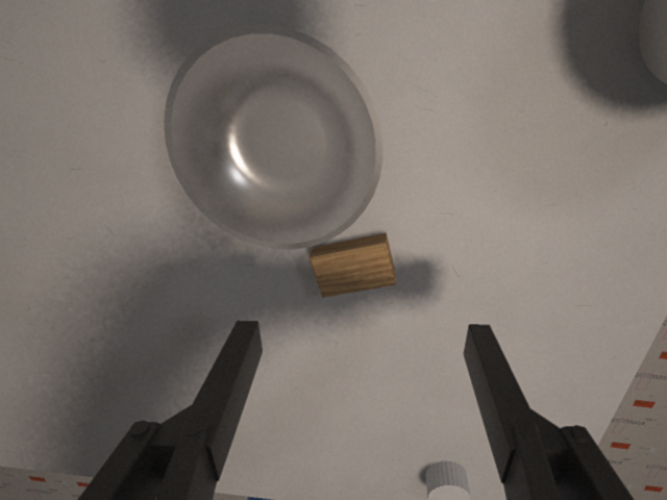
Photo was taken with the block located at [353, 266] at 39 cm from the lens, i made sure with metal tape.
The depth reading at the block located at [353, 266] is 39 cm.
